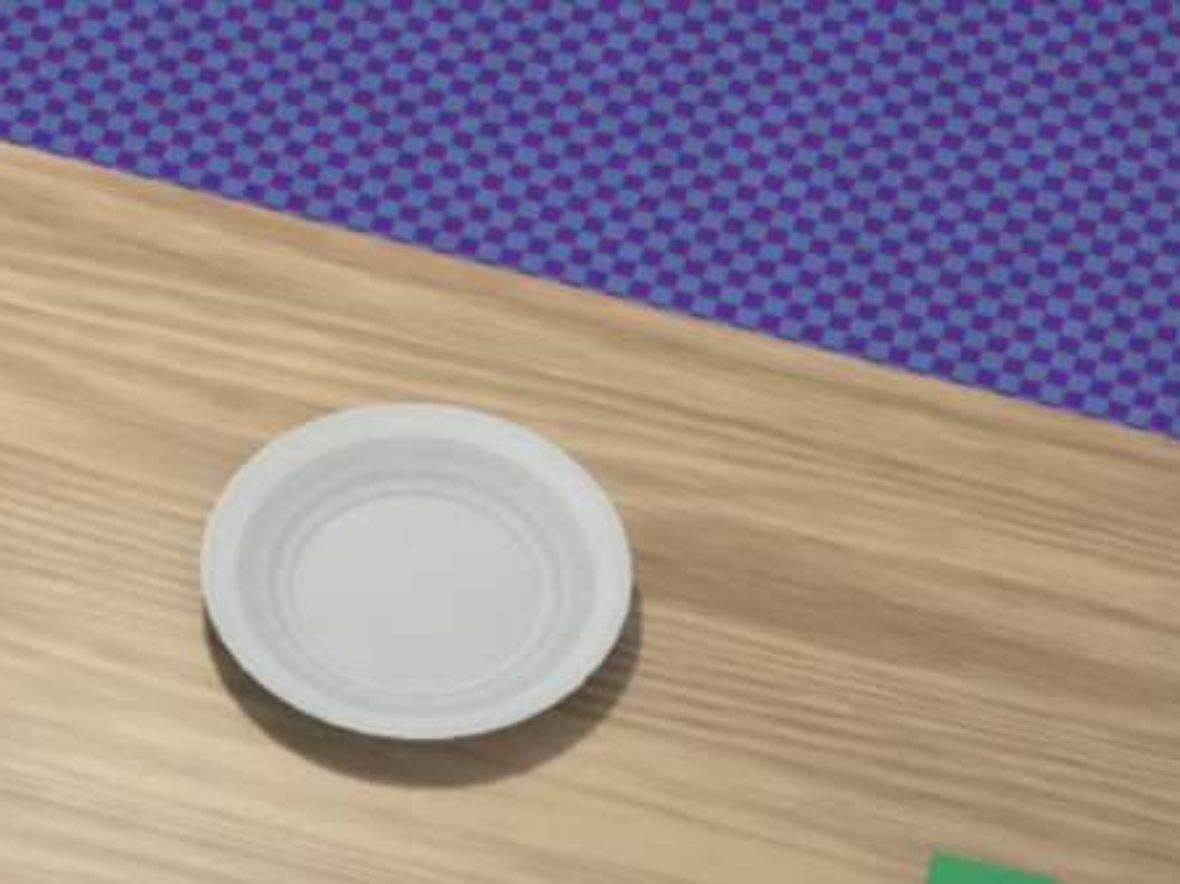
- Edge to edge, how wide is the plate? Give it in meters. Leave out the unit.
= 0.17
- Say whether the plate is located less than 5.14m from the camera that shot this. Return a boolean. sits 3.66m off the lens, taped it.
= True
